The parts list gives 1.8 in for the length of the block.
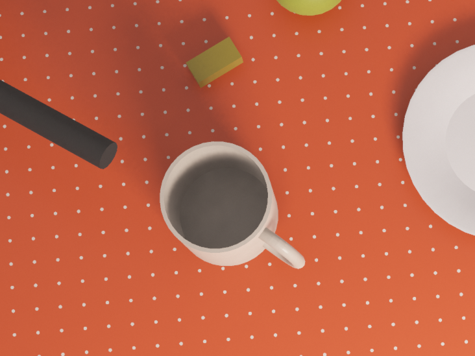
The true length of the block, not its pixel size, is 1.8 in.
